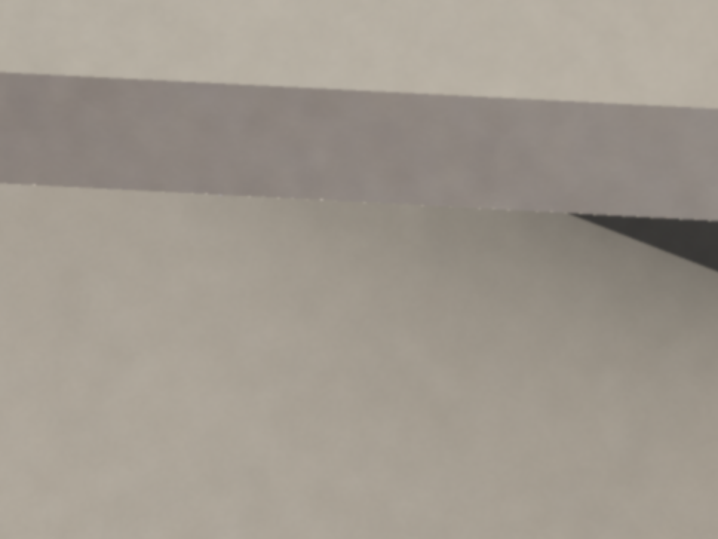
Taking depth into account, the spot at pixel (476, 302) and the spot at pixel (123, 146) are 198 mm apart.
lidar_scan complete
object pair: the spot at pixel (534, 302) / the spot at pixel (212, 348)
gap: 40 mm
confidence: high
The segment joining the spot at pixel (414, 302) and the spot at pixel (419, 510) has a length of 28 mm.
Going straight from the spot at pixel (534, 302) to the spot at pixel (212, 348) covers 40 mm.
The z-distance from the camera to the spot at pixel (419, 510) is 527 mm.
